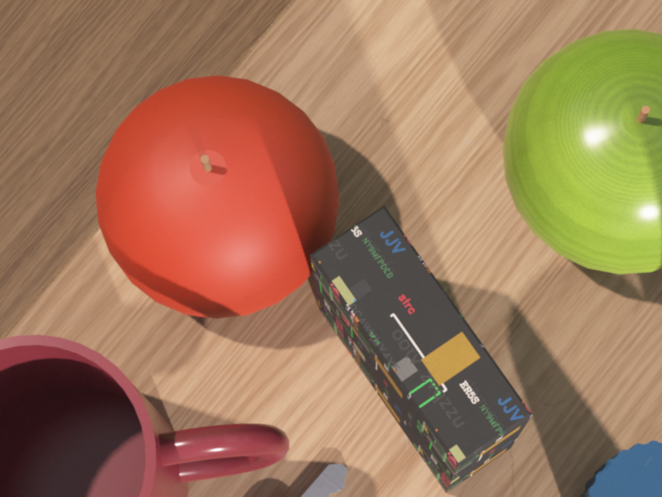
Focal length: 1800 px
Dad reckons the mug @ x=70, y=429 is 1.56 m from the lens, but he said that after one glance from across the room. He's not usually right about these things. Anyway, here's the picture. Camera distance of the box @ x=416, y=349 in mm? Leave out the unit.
520
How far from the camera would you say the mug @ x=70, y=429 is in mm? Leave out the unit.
603
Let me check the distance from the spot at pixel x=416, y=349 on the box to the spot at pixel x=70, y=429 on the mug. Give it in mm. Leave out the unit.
142
